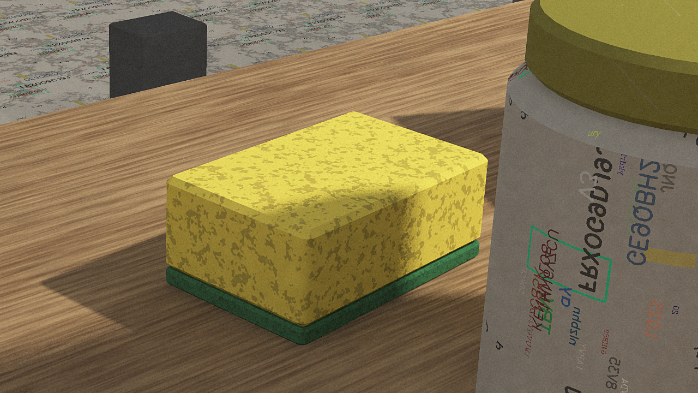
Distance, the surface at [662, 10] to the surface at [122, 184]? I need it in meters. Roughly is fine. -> 0.28 m.
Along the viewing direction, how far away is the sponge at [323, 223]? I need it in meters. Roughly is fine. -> 0.43 m.
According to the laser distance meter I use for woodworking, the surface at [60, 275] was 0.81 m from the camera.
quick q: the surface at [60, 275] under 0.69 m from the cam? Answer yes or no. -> No.
